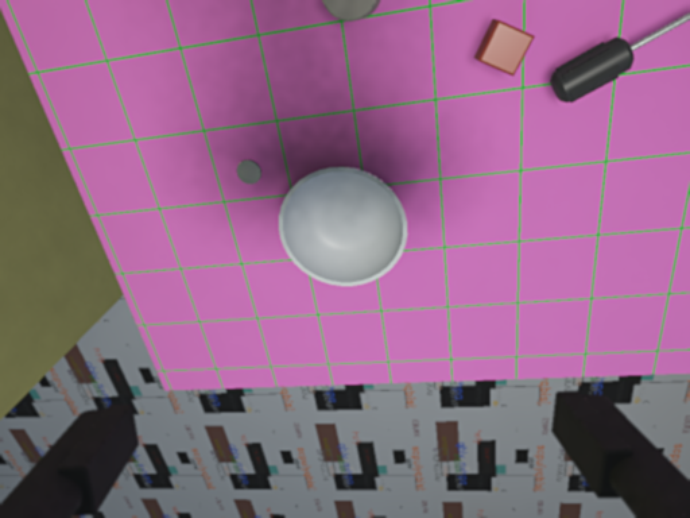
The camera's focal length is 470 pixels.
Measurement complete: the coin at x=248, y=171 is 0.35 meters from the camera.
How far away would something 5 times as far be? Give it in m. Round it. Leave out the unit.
1.75

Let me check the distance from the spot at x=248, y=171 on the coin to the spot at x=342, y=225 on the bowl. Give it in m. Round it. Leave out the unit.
0.08

